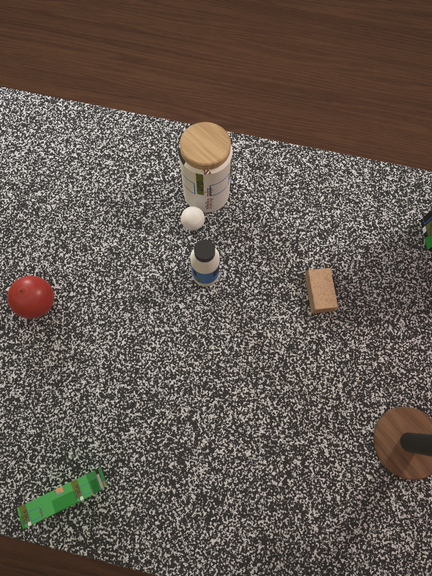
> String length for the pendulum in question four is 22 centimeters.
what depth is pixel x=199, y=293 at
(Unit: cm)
~66.7 cm
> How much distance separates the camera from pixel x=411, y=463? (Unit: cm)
~58.6 cm
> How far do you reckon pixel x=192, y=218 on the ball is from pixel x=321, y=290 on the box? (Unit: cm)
~23.6 cm
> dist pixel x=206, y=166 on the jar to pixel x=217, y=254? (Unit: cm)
~12.7 cm
